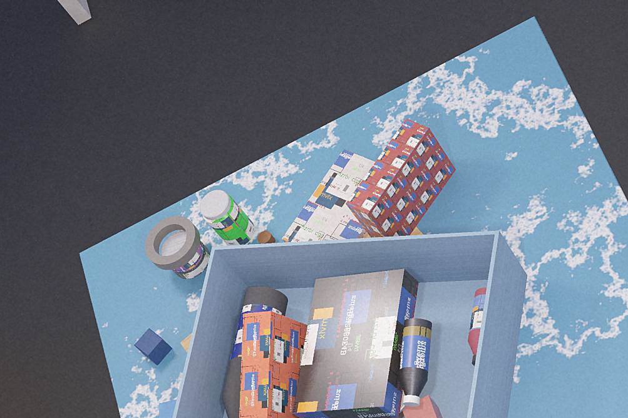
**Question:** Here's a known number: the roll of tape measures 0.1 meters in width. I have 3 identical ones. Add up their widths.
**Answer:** 0.3 meters

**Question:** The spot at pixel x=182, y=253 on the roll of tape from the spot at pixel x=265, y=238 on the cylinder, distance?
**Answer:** 0.15 meters

